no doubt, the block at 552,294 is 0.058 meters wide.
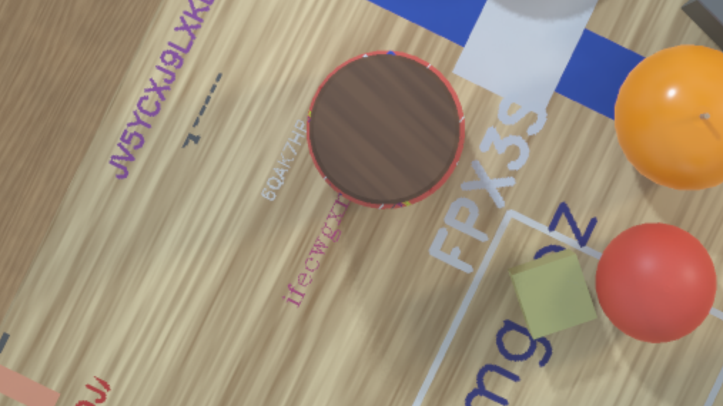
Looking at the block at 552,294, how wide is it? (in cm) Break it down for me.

Physical span = 5.8 cm (from the question)
Answer: 5.8 cm
